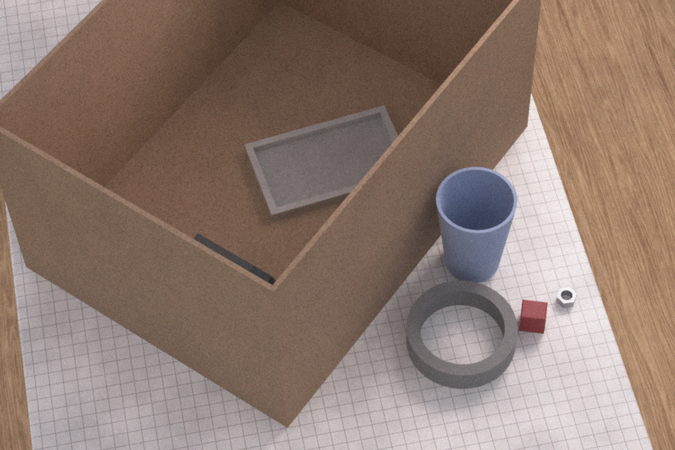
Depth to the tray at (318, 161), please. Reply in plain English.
The distance from the camera to the tray at (318, 161) is 1.66 m.
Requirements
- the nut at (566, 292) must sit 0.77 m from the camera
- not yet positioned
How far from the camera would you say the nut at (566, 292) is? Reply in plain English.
Seen from the camera, the nut at (566, 292) lies at a depth of 1.57 m.
